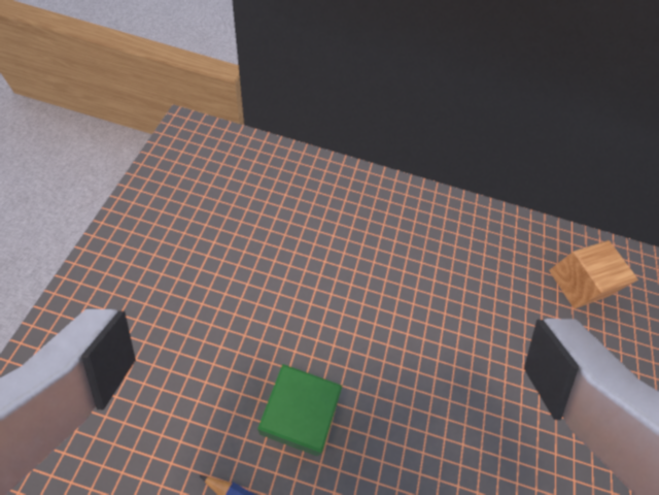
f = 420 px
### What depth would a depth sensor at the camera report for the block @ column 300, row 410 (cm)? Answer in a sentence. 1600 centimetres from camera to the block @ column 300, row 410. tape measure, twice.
1600 centimetres can't be right. It looks like about 22.3 centimetres.

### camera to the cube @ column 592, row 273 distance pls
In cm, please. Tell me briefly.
28.7 centimetres.

